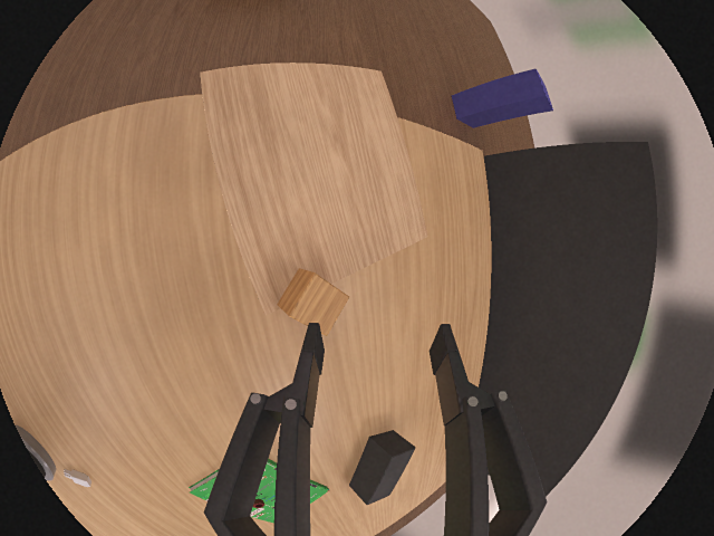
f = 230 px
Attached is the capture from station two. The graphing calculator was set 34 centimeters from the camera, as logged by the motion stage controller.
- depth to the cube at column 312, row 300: 18.8 centimeters.
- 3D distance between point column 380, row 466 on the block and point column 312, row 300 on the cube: 29.2 centimeters.
